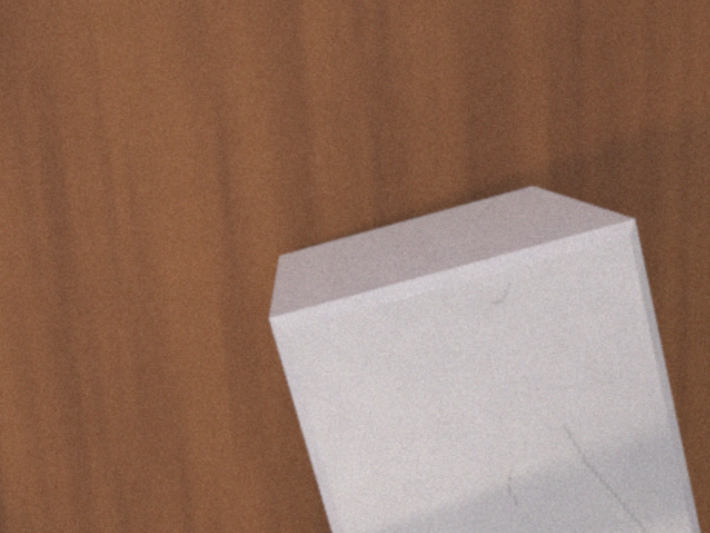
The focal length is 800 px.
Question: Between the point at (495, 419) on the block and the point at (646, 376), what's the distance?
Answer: Approx. 0.7 inches.

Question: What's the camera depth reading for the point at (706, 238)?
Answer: Approx. 5.1 inches.

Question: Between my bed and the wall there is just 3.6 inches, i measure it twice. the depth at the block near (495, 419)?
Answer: Approx. 3.5 inches.

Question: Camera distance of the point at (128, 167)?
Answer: Approx. 4.8 inches.

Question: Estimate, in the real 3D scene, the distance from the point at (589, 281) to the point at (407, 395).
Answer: Approx. 0.9 inches.

